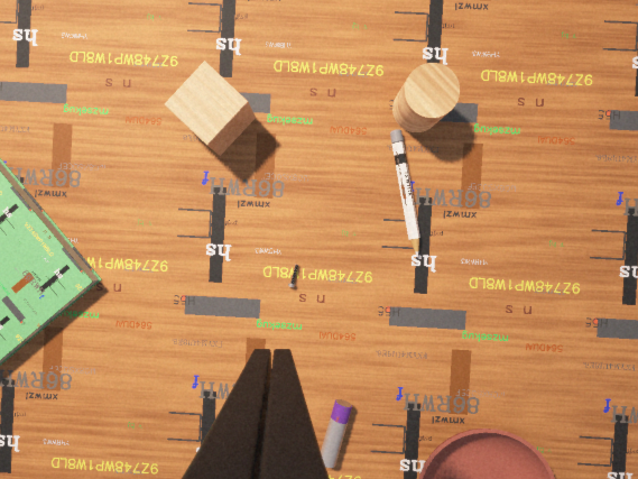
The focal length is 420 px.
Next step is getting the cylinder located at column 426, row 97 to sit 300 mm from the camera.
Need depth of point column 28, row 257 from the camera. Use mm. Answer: Roughly 325 mm
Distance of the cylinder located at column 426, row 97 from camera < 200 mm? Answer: No
